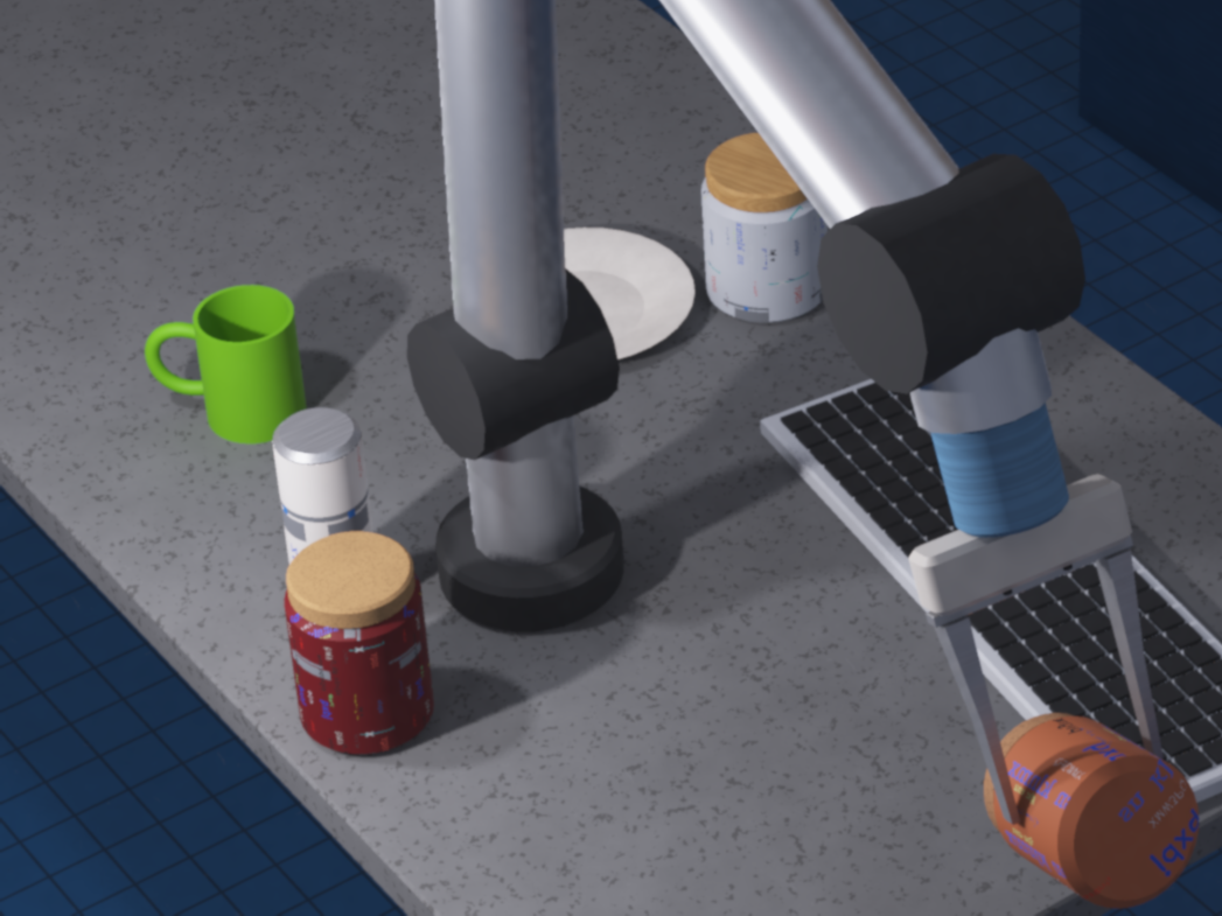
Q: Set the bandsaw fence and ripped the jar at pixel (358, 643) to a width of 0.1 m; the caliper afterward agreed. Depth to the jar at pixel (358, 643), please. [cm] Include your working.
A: True span ~ 10.0 cm, as given
Endpoints: (290, 650), (426, 635)
Span in the image = sqrt((426 - 290)**2 + (650 - 635)**2) = 137 px
Focal length ~ 4110 px
Distance = focal length * true span / span in the image = 4110 * 10.0 / 137 = 300.0 cm
